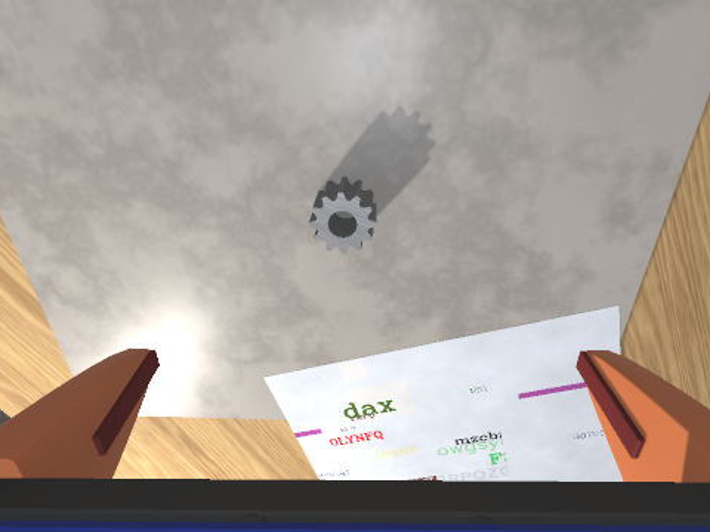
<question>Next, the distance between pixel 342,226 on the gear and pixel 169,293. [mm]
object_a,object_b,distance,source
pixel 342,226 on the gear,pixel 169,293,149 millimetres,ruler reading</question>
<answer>149</answer>
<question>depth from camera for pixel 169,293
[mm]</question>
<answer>339</answer>
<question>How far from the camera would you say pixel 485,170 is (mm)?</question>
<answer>278</answer>
